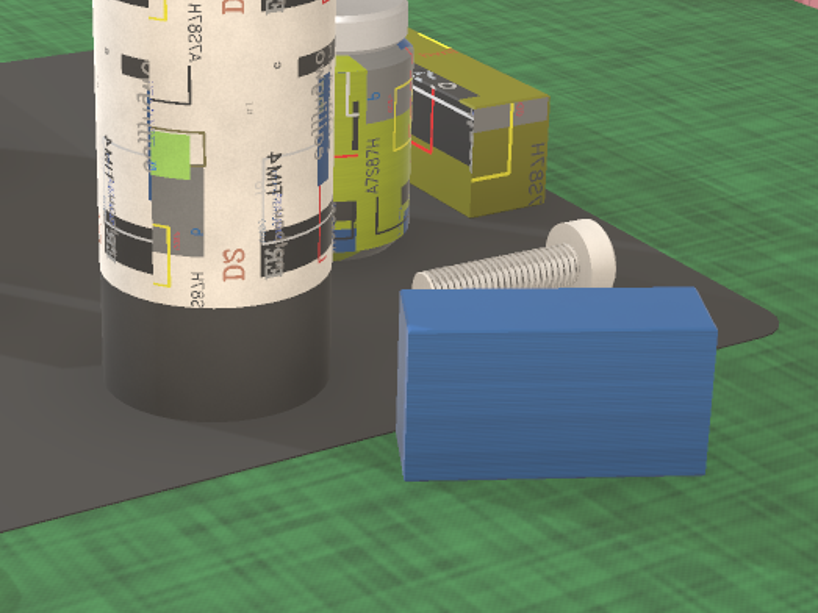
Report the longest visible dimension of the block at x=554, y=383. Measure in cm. approx. 9.6 cm
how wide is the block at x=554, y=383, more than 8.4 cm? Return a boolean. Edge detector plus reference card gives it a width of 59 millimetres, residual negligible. false
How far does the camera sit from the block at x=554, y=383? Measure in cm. approx. 65.5 cm
